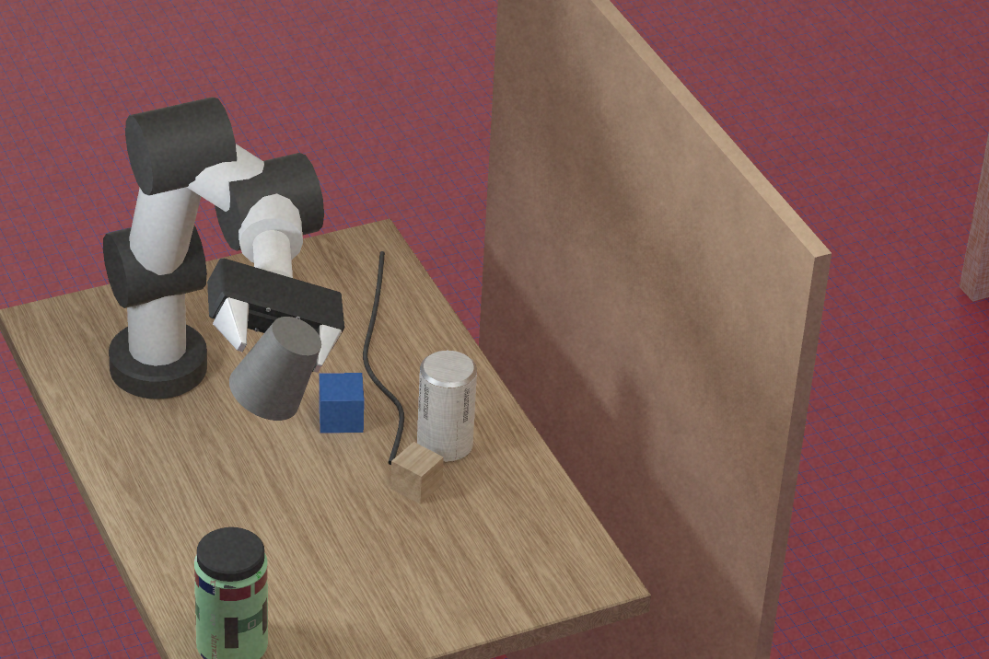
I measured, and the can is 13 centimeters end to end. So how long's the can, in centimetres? 13
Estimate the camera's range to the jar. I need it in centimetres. 289
